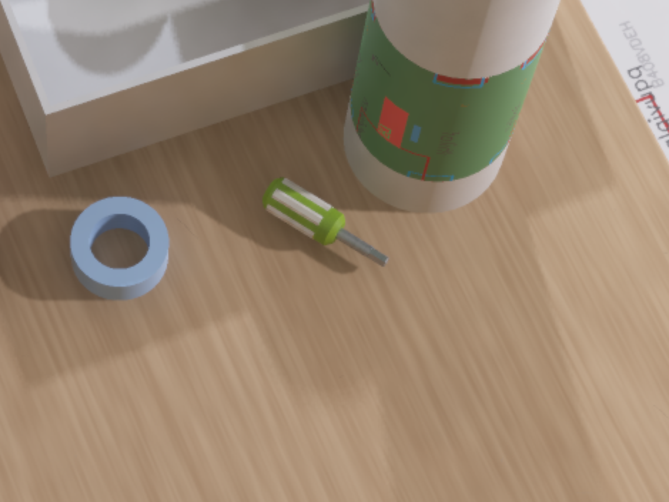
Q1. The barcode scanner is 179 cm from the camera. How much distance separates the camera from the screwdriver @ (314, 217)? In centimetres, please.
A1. The screwdriver @ (314, 217) is at a depth of 121 cm.

